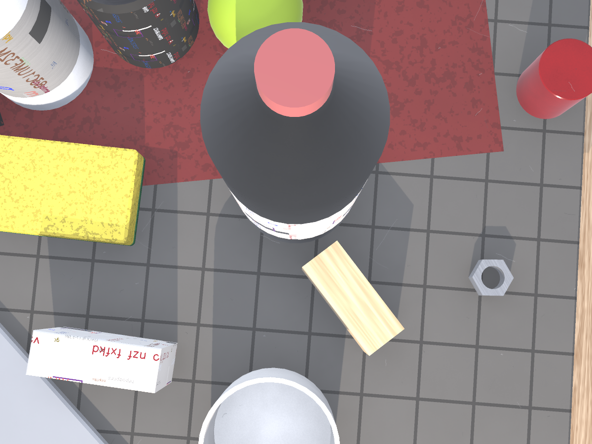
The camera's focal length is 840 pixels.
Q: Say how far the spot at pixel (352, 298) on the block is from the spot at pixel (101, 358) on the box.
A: 0.168m
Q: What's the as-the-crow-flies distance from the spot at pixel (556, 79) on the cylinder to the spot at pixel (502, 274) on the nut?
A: 0.141m
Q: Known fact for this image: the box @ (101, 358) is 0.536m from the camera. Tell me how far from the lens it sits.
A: 0.536m
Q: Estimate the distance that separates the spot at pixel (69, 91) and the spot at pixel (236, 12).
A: 0.138m
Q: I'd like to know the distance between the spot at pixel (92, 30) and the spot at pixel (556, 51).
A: 0.336m
